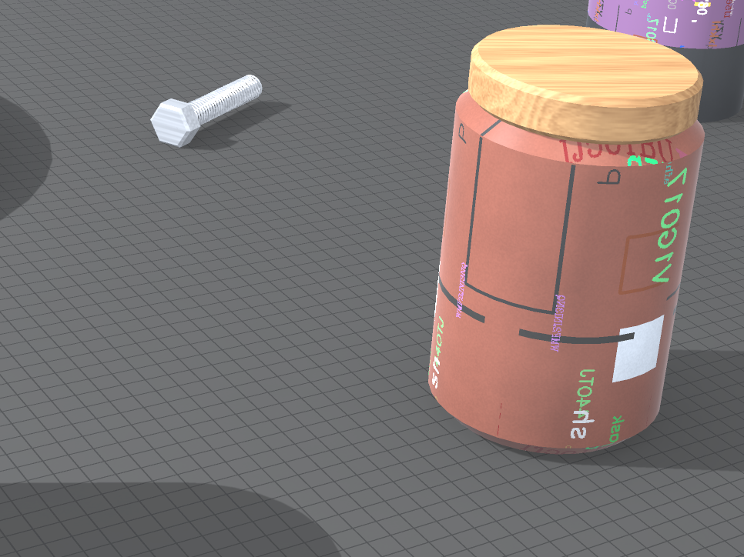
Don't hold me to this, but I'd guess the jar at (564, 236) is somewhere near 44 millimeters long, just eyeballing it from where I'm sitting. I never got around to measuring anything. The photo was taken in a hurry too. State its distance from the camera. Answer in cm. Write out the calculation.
True size ≈ 14.3 cm
Endpoints: (526, 450), (595, 28)
Size in the image = √((595 − 526)² + (450 − 28)²) = 428 px
Focal length ≈ 1760 px
Depth = focal length × true size / size in the image = 1760 × 14.3 / 428 = 58.8 cm
